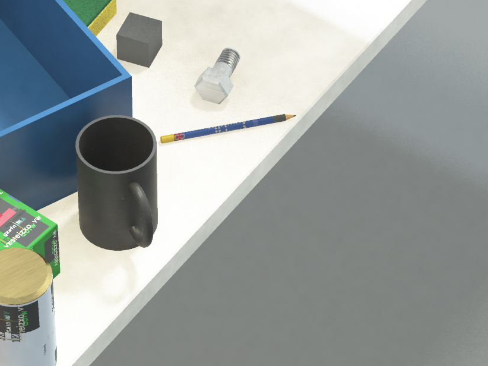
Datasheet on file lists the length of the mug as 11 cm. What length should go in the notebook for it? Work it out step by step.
Real span = 11.0 cm (given)
So the length is 11.0 cm.
